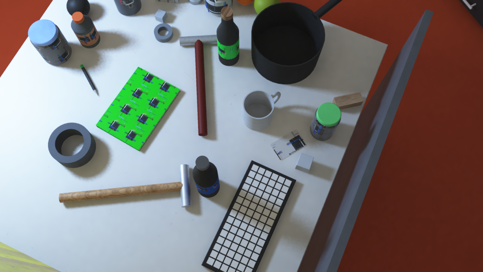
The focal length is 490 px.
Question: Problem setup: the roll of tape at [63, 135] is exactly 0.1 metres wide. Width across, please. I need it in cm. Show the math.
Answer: Real size ≈ 10.0 cm (from the question)
Answer: 10.0 cm
